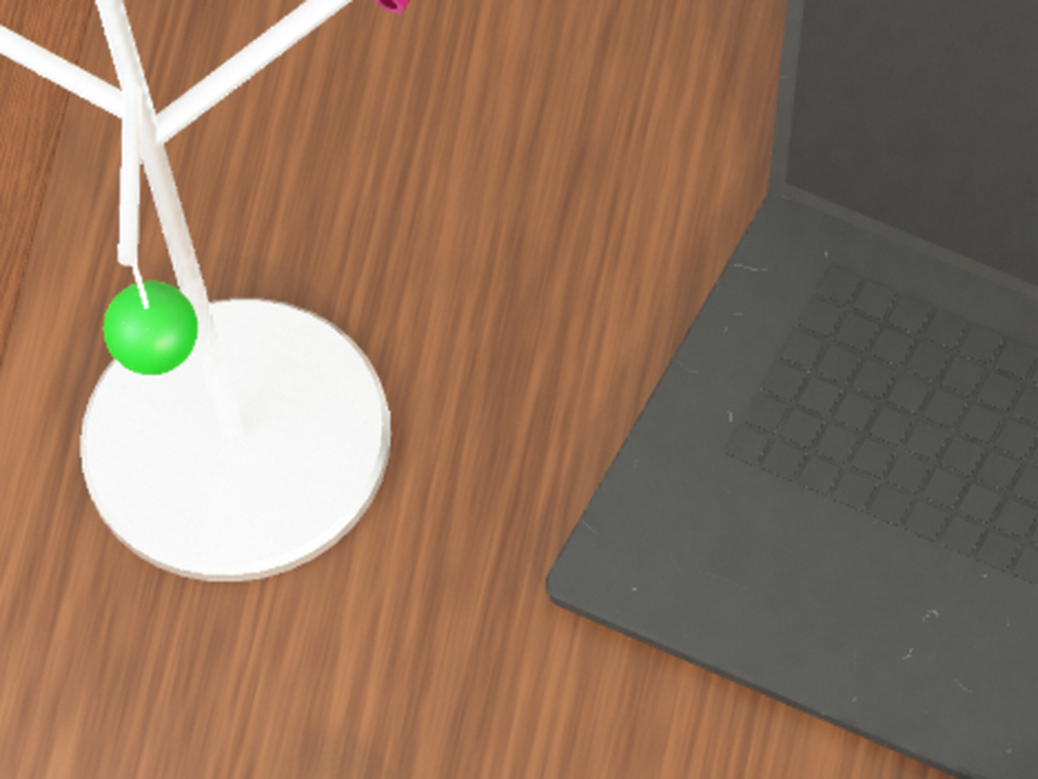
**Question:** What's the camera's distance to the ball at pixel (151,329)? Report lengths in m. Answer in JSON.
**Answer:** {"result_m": 4.25}

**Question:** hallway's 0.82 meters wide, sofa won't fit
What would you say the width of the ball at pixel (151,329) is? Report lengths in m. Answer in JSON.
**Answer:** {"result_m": 0.04}

